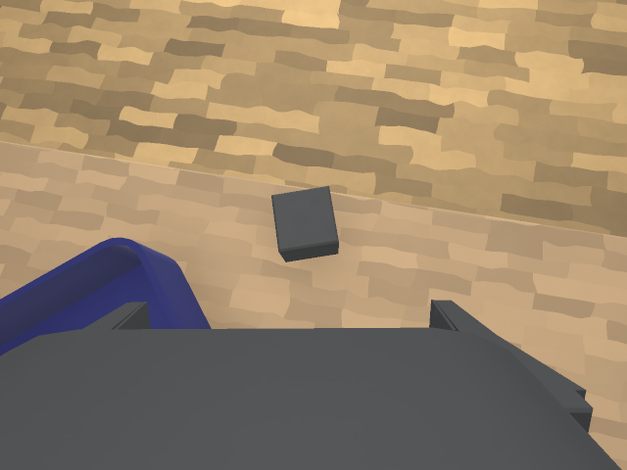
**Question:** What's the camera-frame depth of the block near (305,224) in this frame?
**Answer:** around 272 mm

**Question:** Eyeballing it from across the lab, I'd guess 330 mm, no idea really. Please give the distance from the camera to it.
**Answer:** around 272 mm

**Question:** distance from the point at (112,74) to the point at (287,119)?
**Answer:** around 570 mm

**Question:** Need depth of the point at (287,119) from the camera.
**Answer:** around 1055 mm

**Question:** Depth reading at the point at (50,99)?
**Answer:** around 1117 mm

